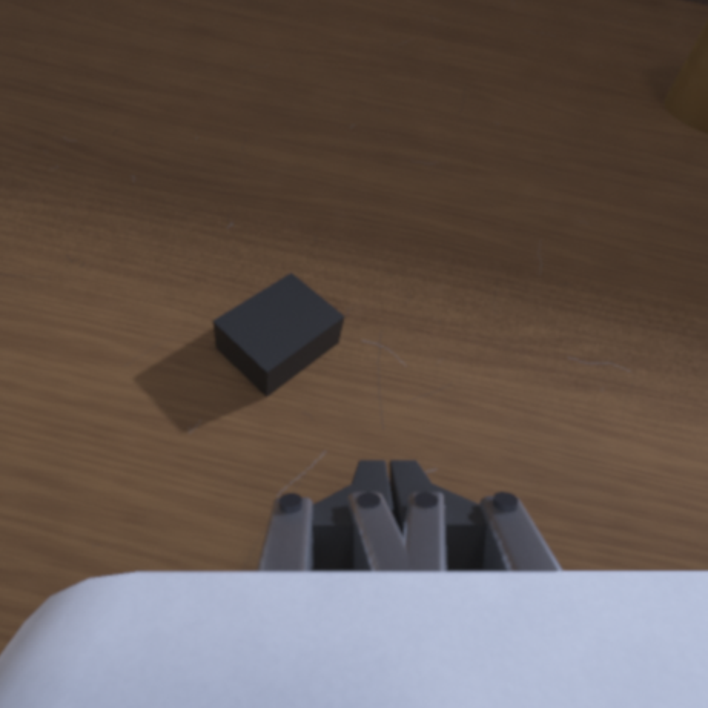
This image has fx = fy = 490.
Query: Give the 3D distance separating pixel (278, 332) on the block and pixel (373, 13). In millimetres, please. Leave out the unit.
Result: 300
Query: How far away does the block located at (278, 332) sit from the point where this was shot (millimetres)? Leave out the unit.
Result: 149
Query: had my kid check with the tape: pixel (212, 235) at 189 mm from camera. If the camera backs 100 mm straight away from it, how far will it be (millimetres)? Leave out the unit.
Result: 289
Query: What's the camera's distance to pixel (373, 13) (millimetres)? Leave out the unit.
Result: 341
